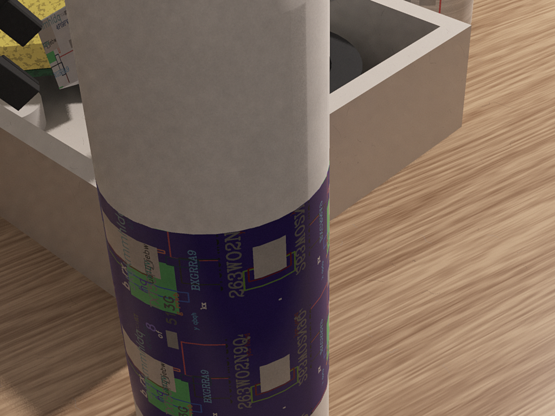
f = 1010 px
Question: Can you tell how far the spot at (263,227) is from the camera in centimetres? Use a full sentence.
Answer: Seen from the camera, the spot at (263,227) lies at a depth of 35 cm.

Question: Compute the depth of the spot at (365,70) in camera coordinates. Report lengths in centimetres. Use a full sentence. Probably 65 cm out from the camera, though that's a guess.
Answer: Seen from the camera, the spot at (365,70) lies at a depth of 69 cm.

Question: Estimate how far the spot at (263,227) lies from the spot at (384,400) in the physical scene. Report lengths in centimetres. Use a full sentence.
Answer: In the real scene, the spot at (384,400) and the spot at (263,227) are separated by 17 cm, point to point.

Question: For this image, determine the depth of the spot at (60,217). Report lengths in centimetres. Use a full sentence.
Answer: The spot at (60,217) sits 55 cm from the camera.

